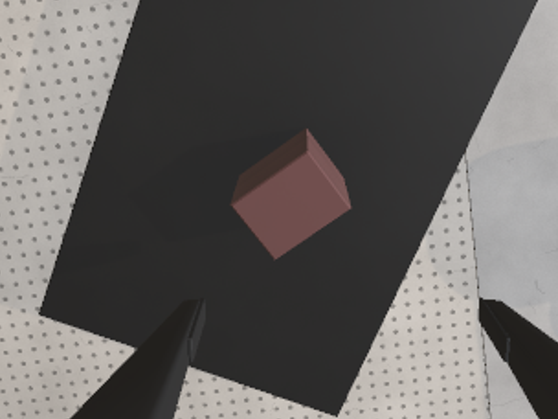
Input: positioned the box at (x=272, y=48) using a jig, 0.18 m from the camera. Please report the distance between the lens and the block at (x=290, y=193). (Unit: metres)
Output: 0.166 m.
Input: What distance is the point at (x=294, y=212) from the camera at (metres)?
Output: 0.168 m.
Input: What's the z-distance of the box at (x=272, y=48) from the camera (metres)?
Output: From what you told me, 0.18 m.
